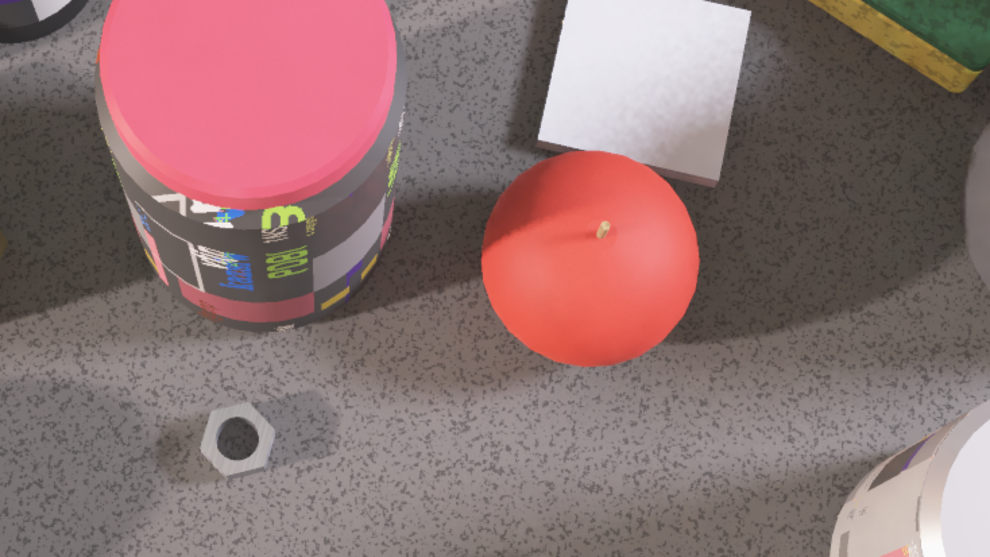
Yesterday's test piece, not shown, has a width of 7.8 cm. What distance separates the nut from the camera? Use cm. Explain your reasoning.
Real size ≈ 2.3 cm
Edges: (210, 412), (264, 469)
Apparent size = √((264 - 210)² + (469 - 412)²) = 79 px
Focal length ≈ 2210 px
Depth = focal length · real size / apparent size = 2210 · 2.3 / 79 = 64.3 cm
